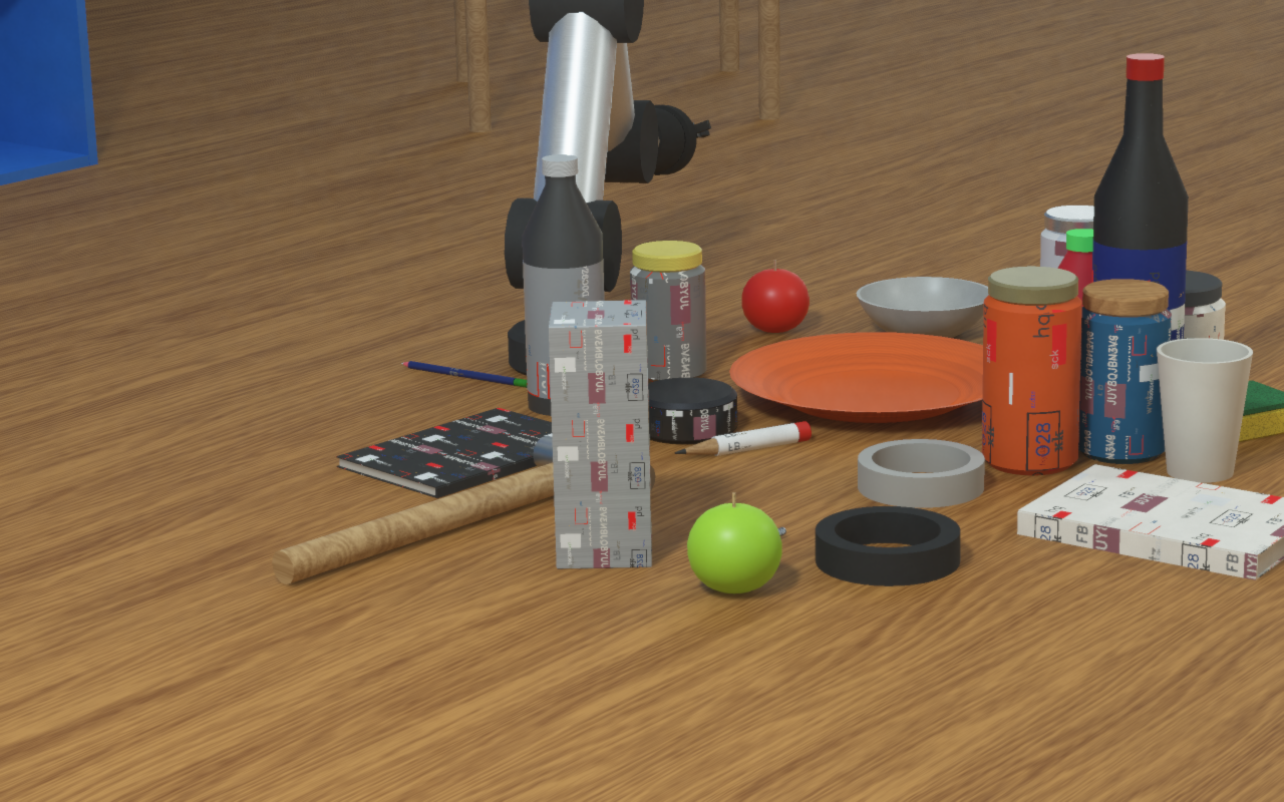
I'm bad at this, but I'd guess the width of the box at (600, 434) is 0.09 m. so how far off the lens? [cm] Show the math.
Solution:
Physical size ≈ 6.8 cm
Endpoints: (552, 435), (648, 433)
Size in the image = √((648 - 552)² + (435 - 433)²) = 96 px
Focal length ≈ 2740 px
Distance = focal length · physical size / size in the image = 2740 · 6.8 / 96 = 194.1 cm
